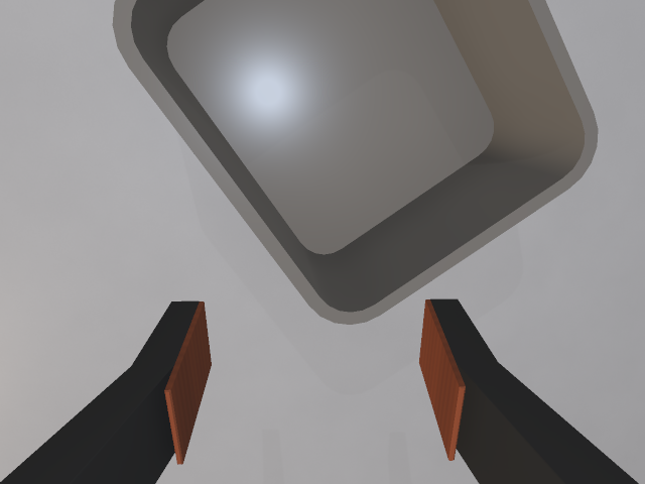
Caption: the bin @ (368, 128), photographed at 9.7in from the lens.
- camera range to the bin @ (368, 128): 9.7in
